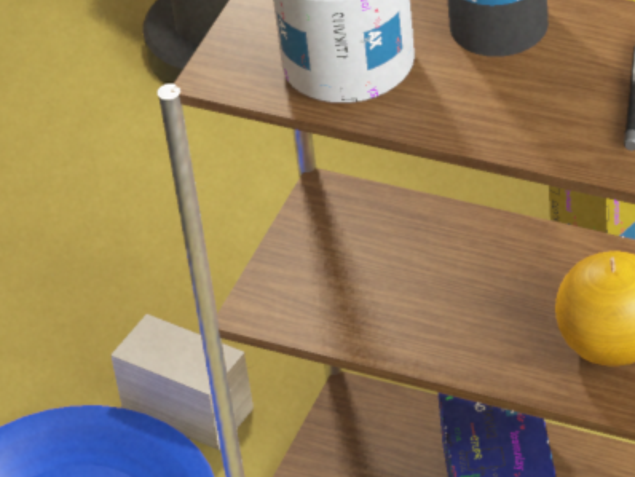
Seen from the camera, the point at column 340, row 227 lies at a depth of 1.93 meters.
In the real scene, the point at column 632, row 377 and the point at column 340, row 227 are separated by 0.24 meters, point to point.
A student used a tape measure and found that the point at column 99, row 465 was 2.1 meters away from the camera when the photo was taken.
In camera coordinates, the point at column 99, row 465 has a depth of 2.1 meters.
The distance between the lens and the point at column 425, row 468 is 2.06 meters.
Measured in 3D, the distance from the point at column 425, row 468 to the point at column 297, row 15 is 0.49 meters.
